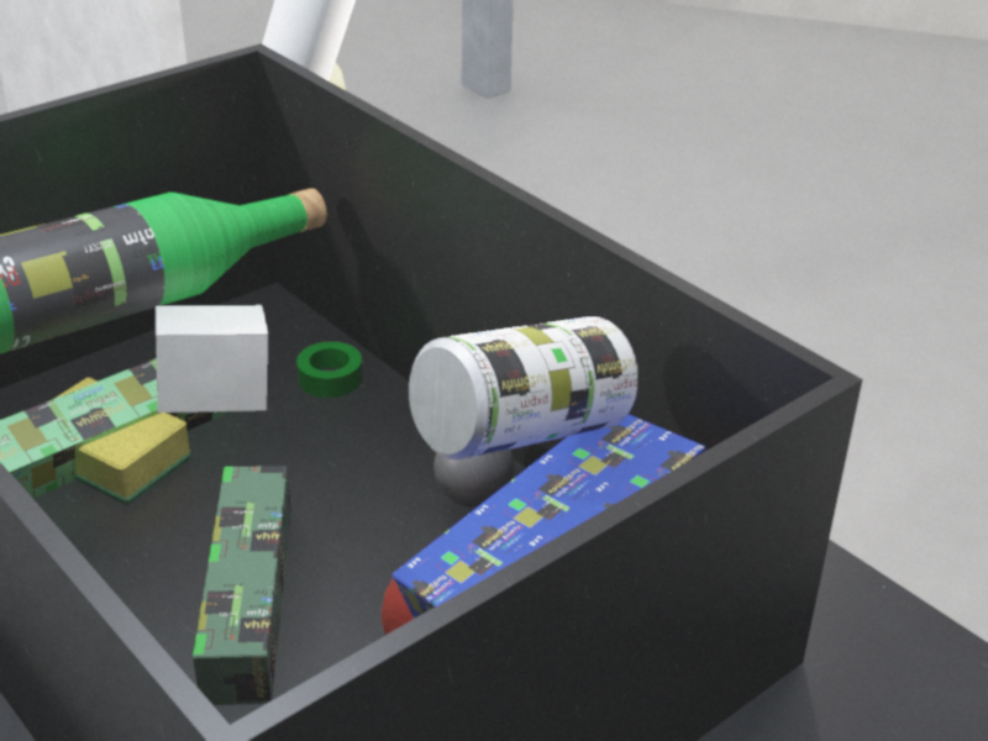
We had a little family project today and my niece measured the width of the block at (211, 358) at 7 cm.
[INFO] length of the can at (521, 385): 12 cm.
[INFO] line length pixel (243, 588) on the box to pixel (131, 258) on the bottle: 23 cm.
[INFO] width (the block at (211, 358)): 7 cm.
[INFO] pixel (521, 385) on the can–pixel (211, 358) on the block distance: 30 cm.
